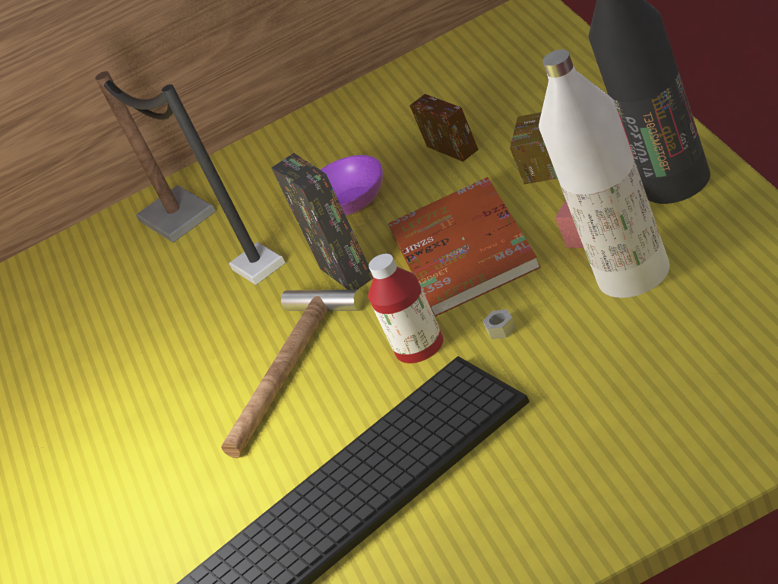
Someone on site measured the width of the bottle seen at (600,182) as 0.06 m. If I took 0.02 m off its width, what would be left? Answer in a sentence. That comes to 0.04 m.
